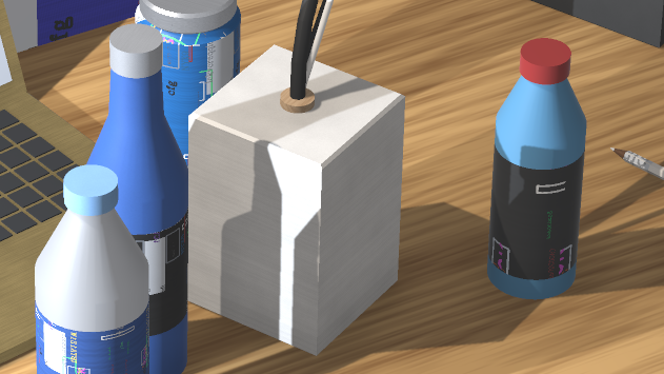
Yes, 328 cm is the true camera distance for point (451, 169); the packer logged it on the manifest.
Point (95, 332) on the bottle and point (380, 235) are 32 cm apart.
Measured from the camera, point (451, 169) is 328 cm away.
